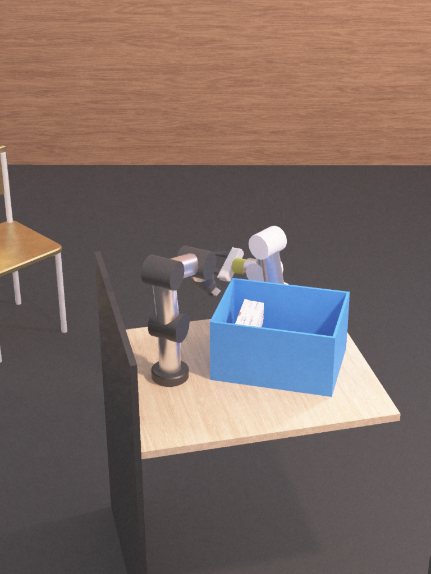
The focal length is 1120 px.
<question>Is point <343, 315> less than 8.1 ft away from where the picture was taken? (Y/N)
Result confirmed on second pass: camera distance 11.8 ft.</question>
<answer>N.</answer>
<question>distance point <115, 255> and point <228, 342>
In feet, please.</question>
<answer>8.7</answer>
